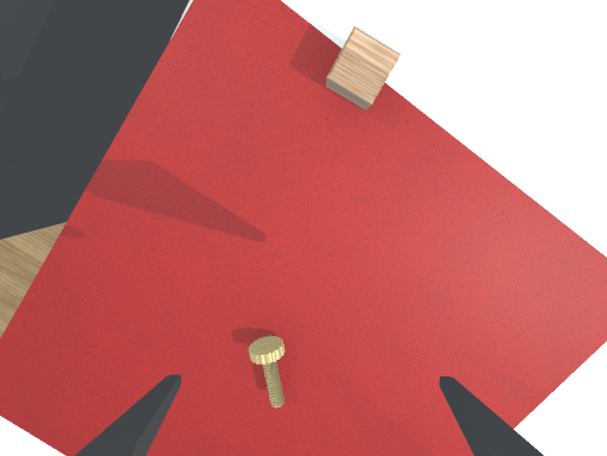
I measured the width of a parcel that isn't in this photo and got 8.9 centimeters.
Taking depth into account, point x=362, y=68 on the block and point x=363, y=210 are 8.4 centimeters apart.
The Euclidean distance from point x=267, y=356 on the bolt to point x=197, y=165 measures 13.1 centimeters.
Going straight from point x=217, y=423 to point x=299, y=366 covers 8.1 centimeters.
